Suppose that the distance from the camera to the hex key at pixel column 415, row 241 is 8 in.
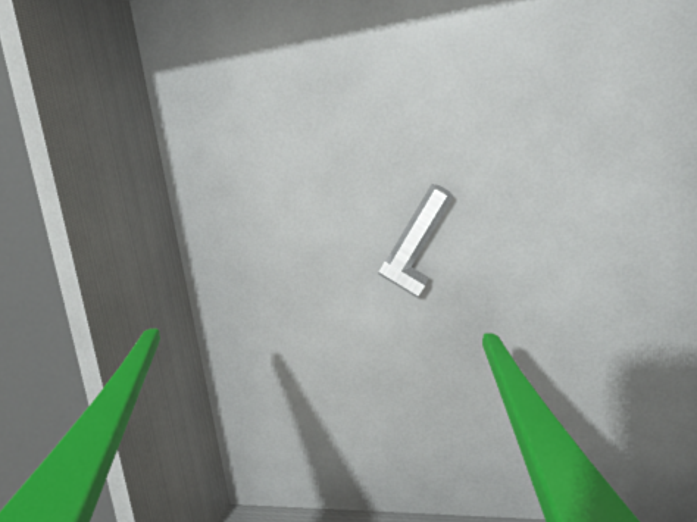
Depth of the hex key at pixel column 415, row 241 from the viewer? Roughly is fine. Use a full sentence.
The camera sees the hex key at pixel column 415, row 241 at a depth of 8 in.
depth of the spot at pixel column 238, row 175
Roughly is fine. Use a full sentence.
The distance between the lens and the spot at pixel column 238, row 175 is 9 in.
